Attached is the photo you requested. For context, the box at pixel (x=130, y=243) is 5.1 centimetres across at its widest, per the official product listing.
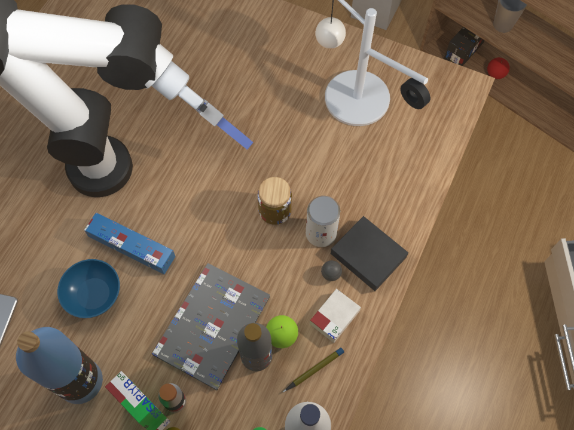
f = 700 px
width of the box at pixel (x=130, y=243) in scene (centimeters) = 5.1
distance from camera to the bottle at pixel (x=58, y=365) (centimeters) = 114.2
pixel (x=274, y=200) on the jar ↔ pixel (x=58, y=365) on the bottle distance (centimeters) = 52.6
